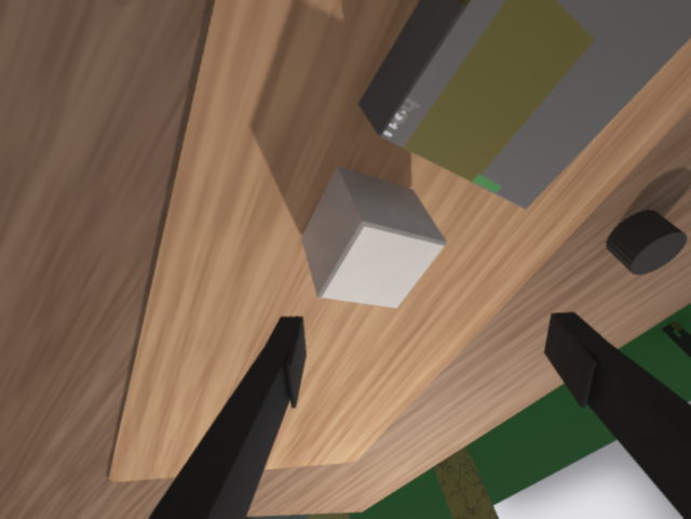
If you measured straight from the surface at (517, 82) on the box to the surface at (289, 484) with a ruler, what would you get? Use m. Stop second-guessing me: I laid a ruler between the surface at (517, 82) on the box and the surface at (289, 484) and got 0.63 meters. It comes to 0.63 meters.
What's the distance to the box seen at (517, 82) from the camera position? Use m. 0.21 meters.
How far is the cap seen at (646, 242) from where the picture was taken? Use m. The camera is 0.36 meters from the cap seen at (646, 242).
